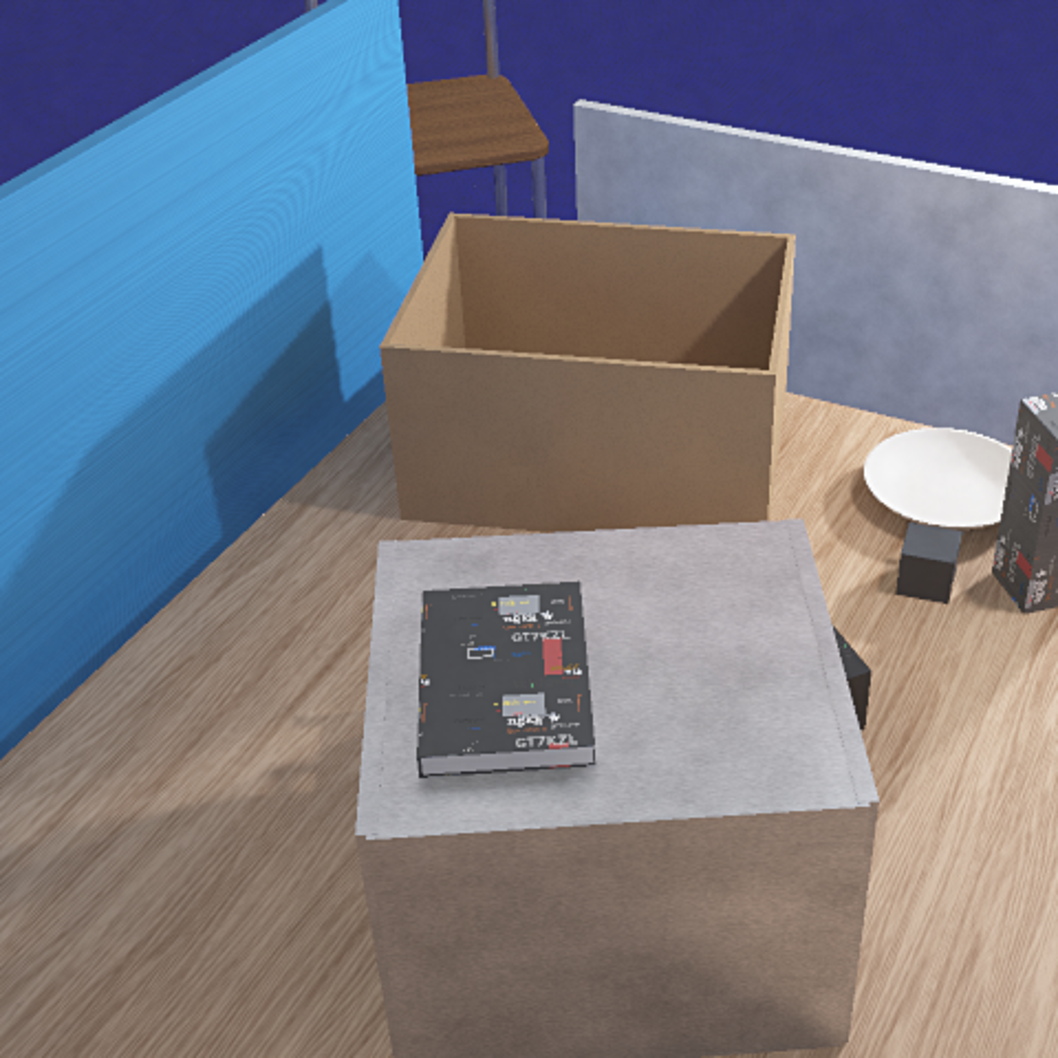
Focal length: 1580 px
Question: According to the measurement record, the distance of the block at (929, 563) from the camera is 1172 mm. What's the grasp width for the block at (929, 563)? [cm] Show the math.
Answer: Depth = 117.2 cm (your figure)
Edges: (900, 558), (956, 568)
Apparent span = √((956 − 900)² + (568 − 558)²) = 57 px
Actual span = depth × apparent span ÷ focal length = 117.2 × 57 ÷ 1580 = 4.2 cm
